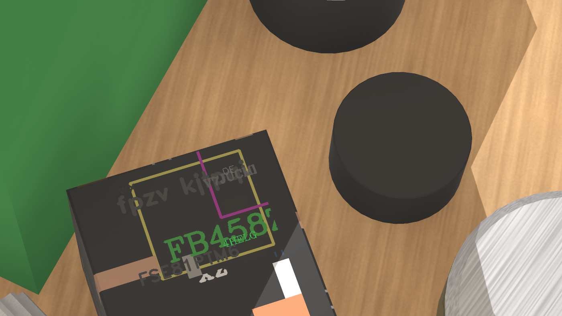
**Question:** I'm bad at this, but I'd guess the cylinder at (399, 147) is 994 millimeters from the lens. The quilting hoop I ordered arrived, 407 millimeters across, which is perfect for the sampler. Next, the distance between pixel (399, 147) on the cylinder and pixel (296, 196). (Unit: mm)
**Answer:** My estimate is 43 millimeters.

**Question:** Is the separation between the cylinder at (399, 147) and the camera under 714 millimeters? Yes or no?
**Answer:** yes

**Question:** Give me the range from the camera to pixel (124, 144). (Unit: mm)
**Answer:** Its depth is about 598 millimeters.

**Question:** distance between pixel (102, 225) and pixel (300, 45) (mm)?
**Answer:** Approximately 135 millimeters.

